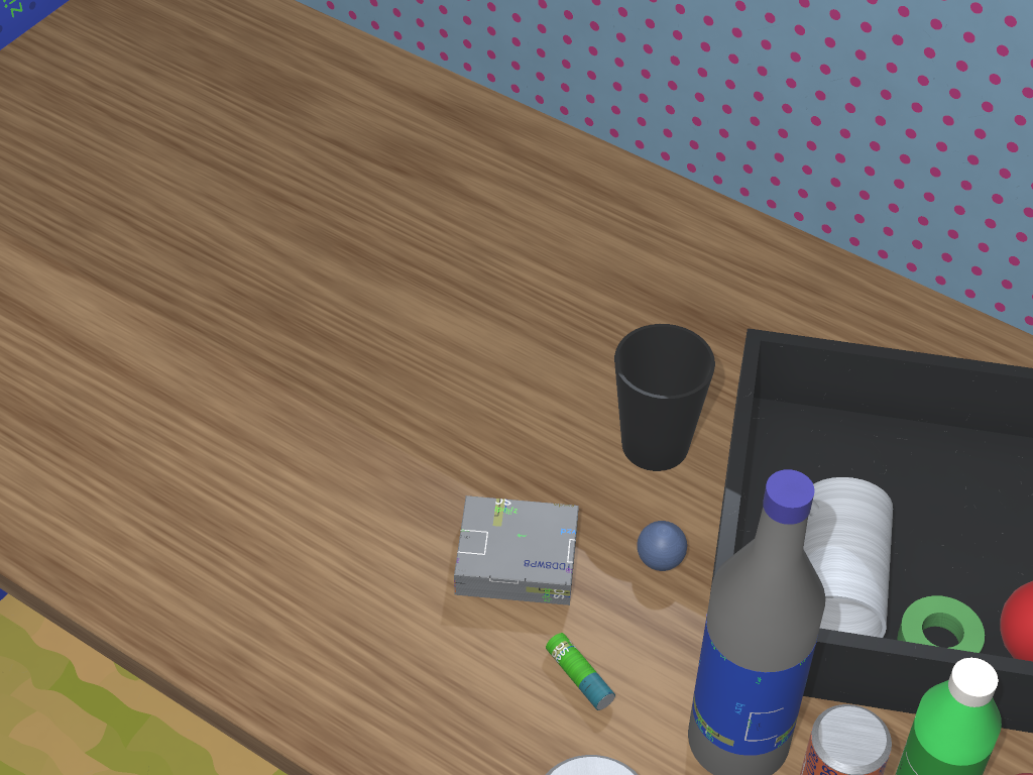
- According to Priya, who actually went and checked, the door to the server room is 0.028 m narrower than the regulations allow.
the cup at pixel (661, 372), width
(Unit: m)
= 0.07
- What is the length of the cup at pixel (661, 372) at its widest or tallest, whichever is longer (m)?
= 0.12
